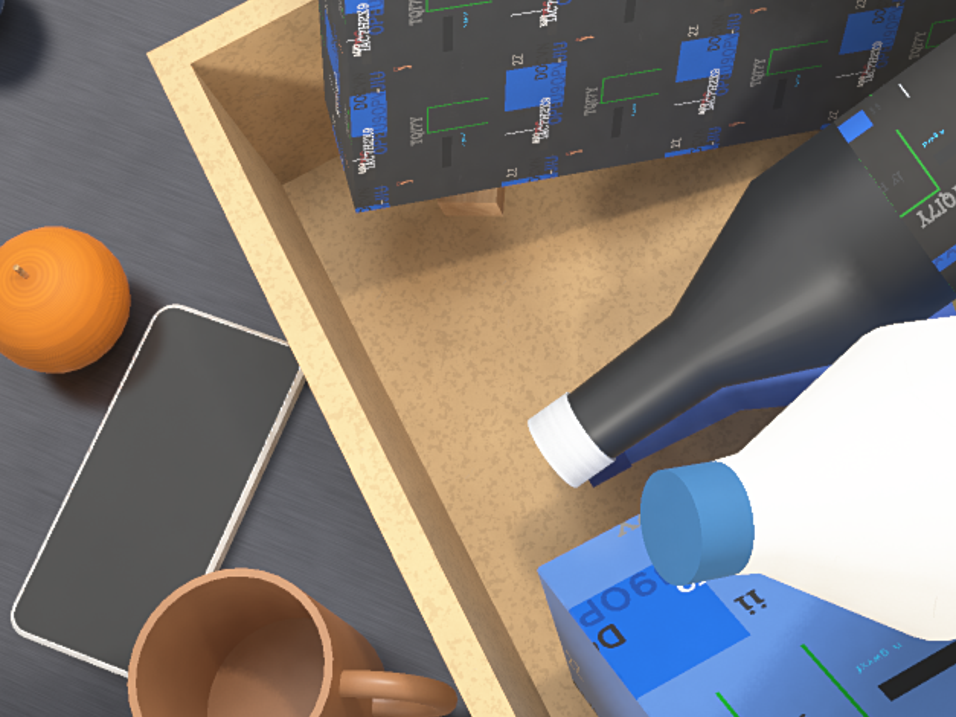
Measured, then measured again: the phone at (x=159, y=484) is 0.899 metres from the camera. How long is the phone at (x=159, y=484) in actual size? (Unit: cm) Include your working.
Distance = 89.9 cm (as stated)
Edges: (81, 659), (242, 326)
Size in the image = √((242 - 81)² + (659 - 326)²) = 370 px
Focal length ≈ 2080 px
Physical size = distance · size in the image / focal length = 89.9 · 370 / 2080 = 16.0 cm
